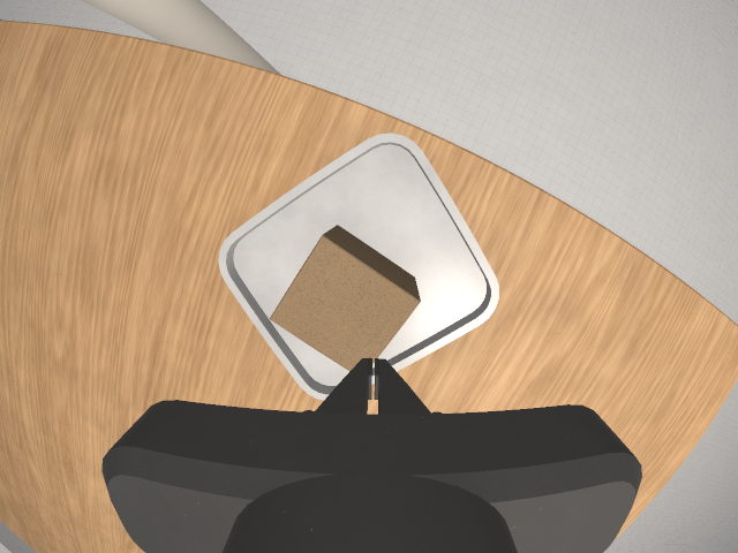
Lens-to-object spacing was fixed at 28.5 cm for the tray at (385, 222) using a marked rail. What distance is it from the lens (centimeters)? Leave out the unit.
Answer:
28.5
